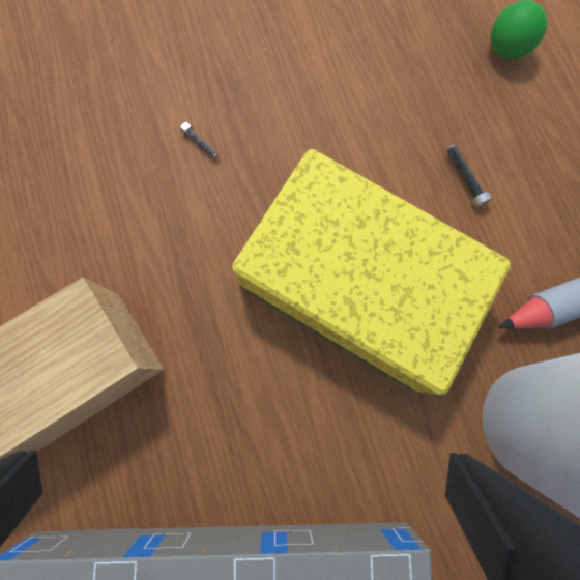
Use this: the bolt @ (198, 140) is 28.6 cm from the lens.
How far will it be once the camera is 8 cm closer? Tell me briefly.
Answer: That comes to 20.6 cm.
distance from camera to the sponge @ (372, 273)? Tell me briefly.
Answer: 23 cm from the camera.
